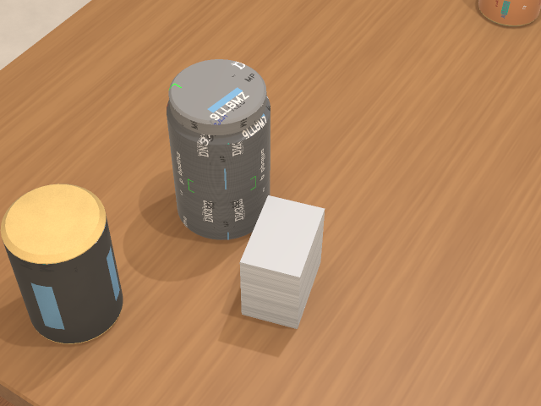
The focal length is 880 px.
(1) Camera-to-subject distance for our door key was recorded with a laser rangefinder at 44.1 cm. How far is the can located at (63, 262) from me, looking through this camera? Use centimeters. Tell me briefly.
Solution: Somewhere near 60.9 cm.
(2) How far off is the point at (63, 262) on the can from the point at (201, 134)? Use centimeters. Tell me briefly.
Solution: About 14.1 cm apart.
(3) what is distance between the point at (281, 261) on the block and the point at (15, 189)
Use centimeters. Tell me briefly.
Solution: Roughly 28.1 cm in a straight line.
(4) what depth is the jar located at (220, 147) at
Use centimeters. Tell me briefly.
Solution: About 66.6 cm.
